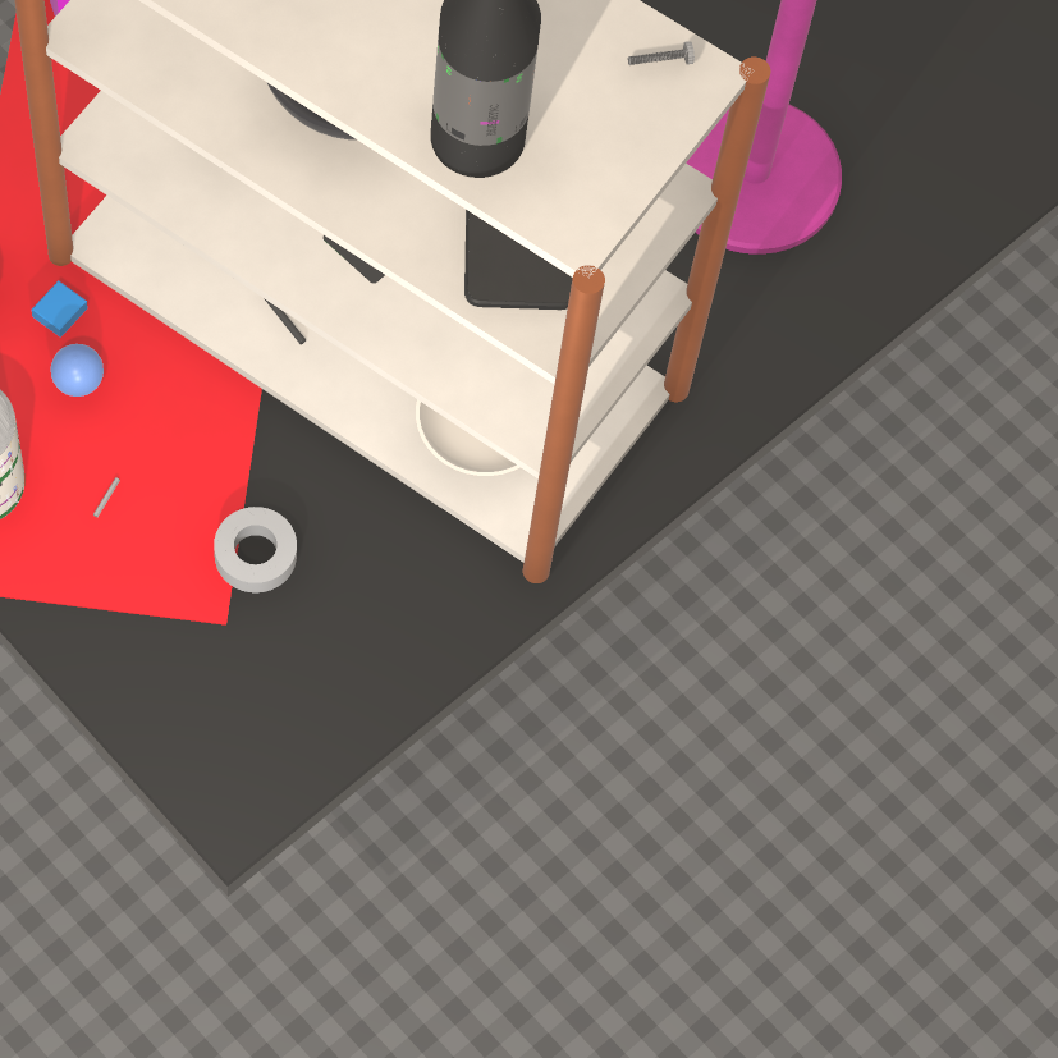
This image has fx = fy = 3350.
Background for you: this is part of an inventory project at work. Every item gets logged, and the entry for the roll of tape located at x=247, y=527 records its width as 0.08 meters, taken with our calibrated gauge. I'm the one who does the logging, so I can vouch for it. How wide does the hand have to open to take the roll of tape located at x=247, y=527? 0.08 meters wide.
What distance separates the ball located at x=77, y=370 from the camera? 3.33 meters.
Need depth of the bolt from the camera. The camera is 2.8 meters from the bolt.
